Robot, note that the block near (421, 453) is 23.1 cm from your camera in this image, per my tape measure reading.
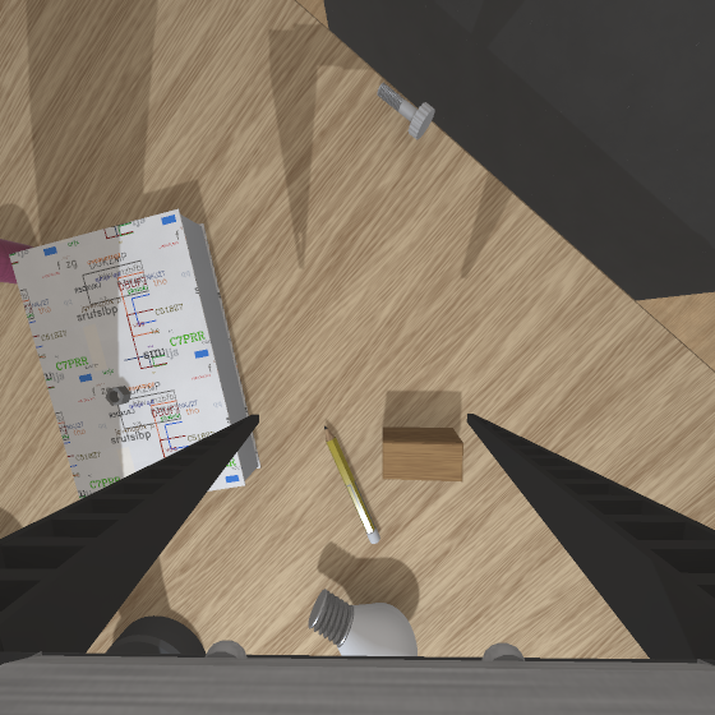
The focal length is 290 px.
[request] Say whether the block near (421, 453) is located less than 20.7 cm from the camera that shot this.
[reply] no
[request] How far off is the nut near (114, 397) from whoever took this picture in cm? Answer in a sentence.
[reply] Measured from the camera, the nut near (114, 397) is 25.1 cm away.
